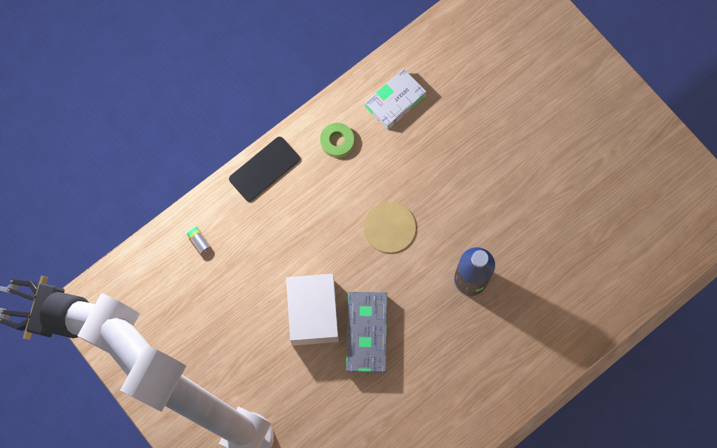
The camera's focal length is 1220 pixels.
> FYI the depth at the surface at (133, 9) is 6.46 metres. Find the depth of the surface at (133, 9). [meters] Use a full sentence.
The distance between the lens and the surface at (133, 9) is 6.46 metres.
